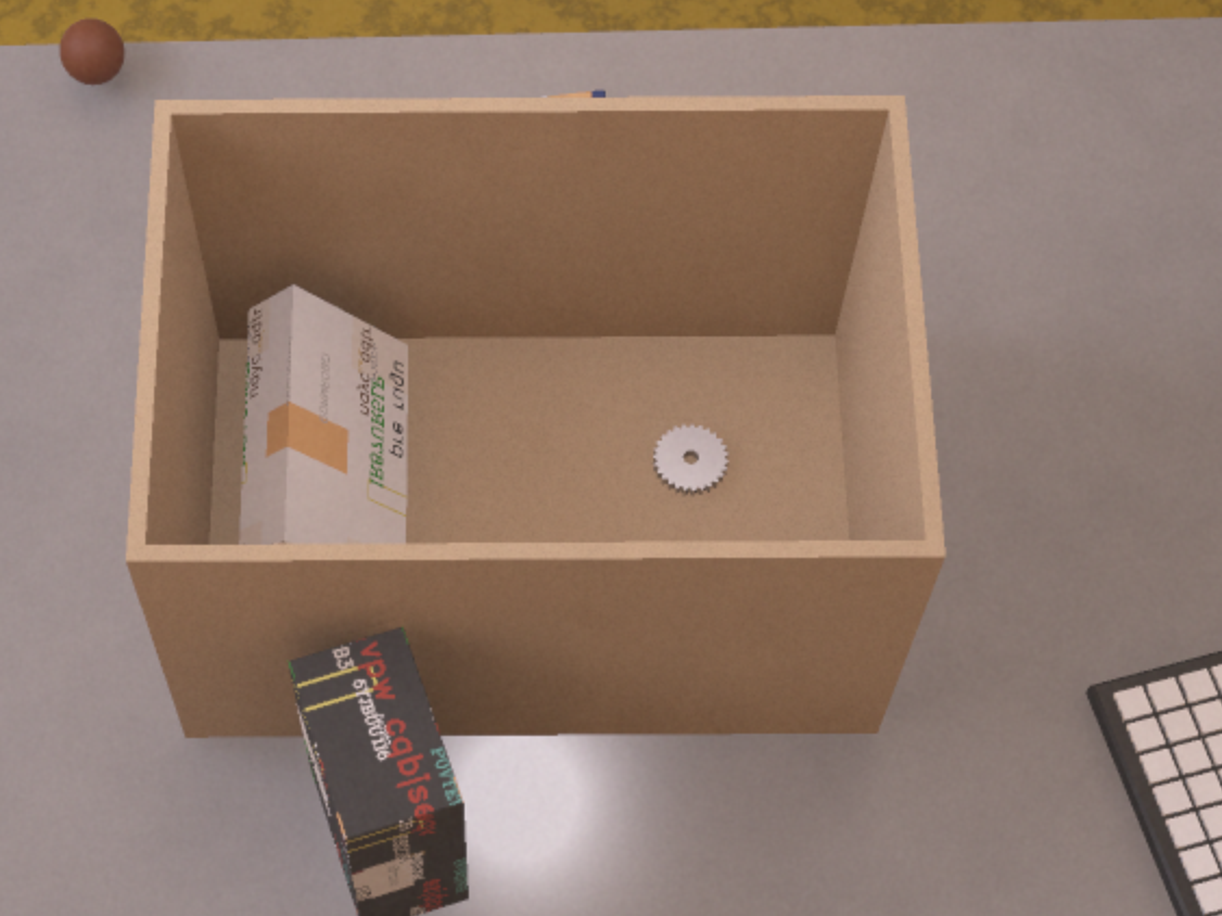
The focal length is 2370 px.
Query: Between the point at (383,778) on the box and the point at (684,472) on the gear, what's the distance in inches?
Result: approximately 12.6 inches
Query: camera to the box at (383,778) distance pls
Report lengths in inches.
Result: approximately 44.5 inches
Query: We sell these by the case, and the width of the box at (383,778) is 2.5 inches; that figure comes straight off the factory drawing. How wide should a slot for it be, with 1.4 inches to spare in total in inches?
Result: 3.9 inches
